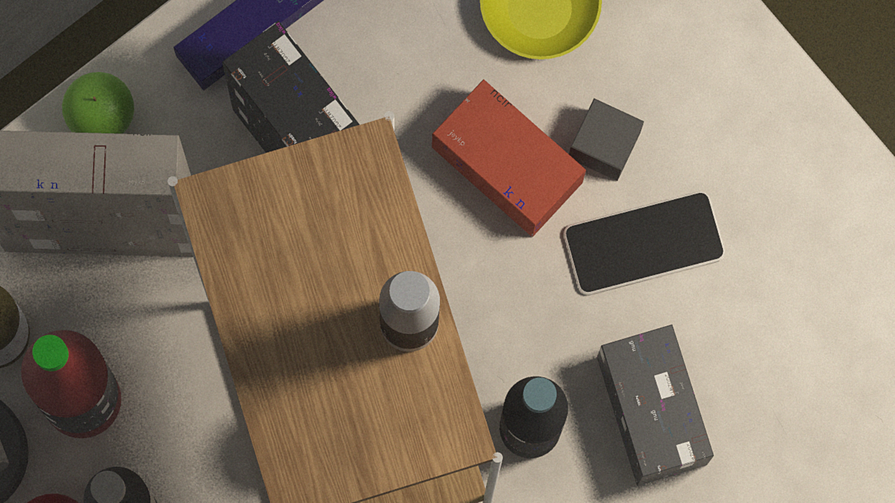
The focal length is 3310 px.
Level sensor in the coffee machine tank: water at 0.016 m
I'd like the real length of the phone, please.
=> About 0.15 m
